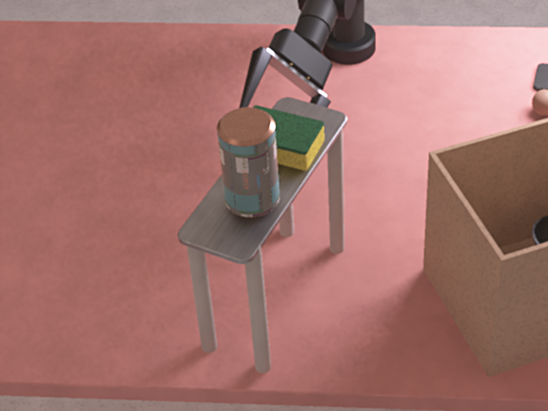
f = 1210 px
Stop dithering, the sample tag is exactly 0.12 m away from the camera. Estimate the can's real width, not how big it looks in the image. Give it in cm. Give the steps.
Distance ≈ 139.2 cm
Edges: (221, 164), (276, 160)
Size in pixels = √((276 − 221)² + (164 − 160)²) = 55 px
Real size = distance × size in pixels ÷ focal length = 139.2 × 55 ÷ 1210 = 6.3 cm
